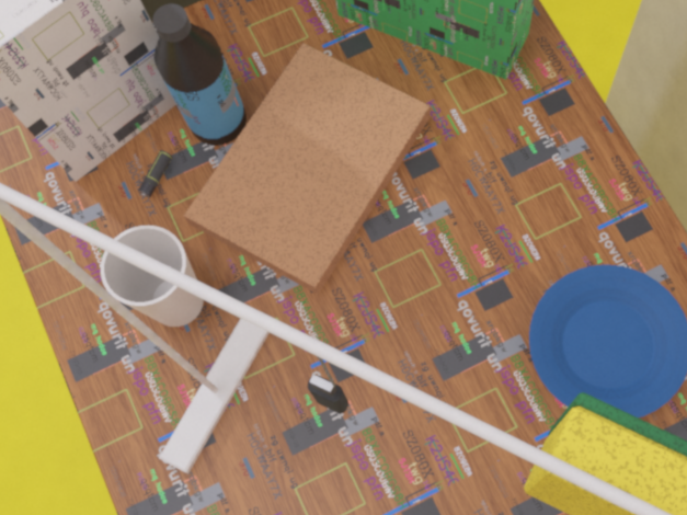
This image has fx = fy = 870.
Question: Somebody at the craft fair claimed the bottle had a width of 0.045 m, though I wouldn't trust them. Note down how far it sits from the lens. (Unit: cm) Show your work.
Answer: Physical size ~ 5.8 cm
Endpoints: (168, 88), (224, 60)
Apparent size = sqrt((224 - 168)**2 + (88 - 60)**2) = 63 px
Distance from the camera = focal length * physical size / apparent size = 870 * 5.8 / 63 = 80.1 cm
